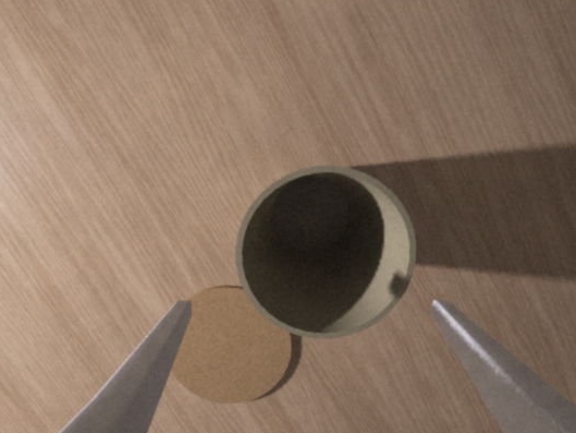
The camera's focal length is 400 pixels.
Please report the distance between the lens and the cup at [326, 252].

Roughly 27 cm

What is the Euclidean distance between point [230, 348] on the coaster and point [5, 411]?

Roughly 18.2 cm

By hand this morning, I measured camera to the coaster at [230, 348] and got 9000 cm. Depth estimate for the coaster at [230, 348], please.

It looks closer to 29.1 cm, so I'd double-check that 9000 cm.

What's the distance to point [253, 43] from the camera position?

Roughly 24.9 cm

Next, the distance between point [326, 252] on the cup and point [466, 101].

Roughly 13.5 cm

